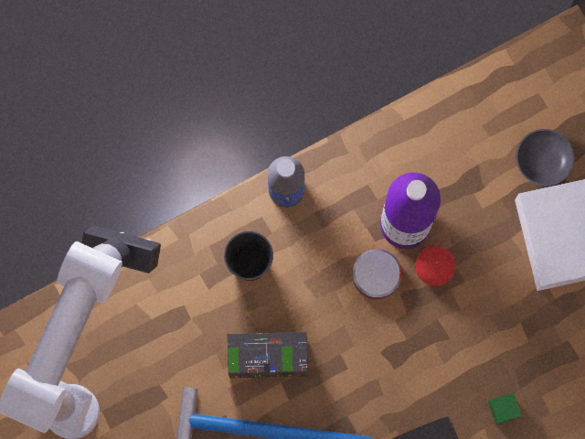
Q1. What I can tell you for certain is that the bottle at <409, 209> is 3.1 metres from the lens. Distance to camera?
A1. 3.1 metres.

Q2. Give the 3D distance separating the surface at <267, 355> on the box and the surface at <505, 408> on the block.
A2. 0.44 metres.

